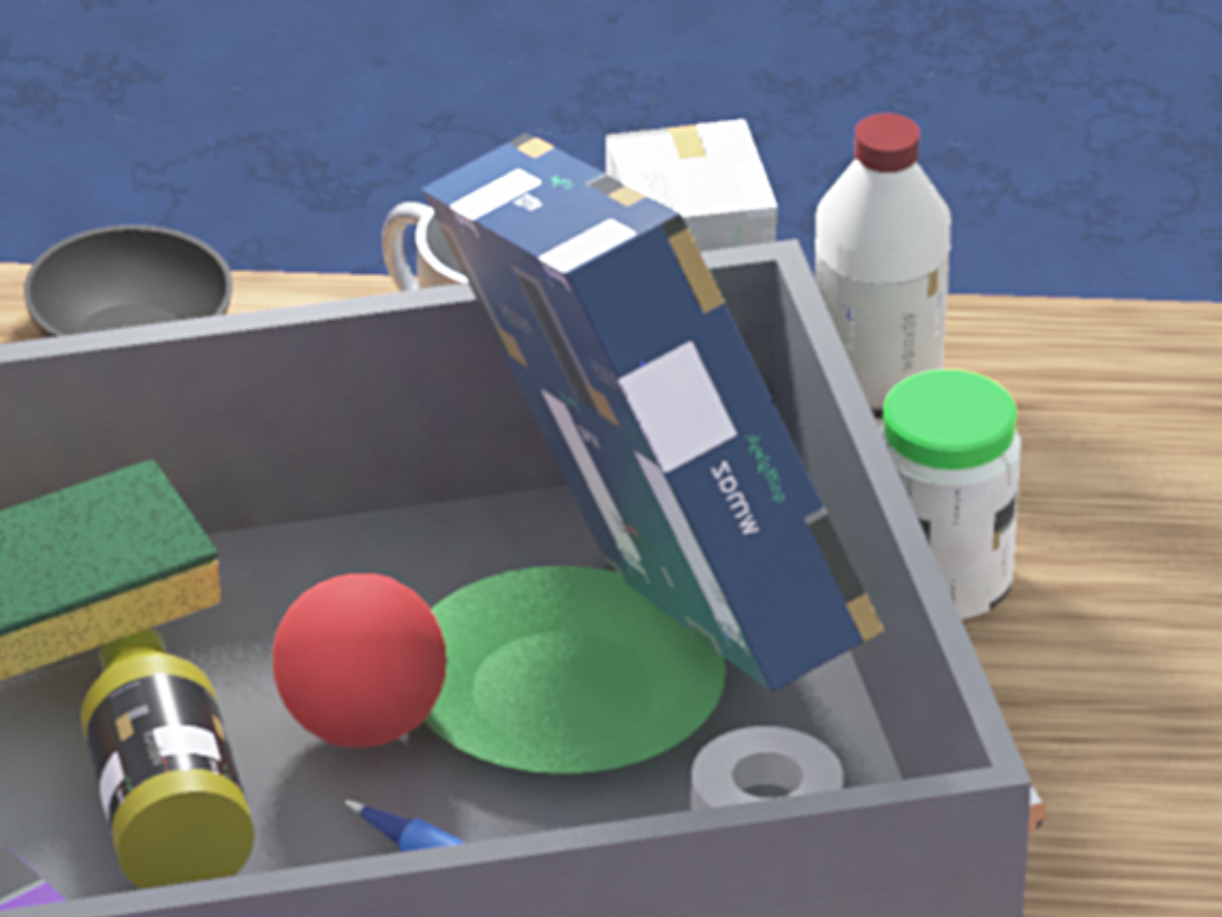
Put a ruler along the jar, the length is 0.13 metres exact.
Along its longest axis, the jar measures 0.13 metres.
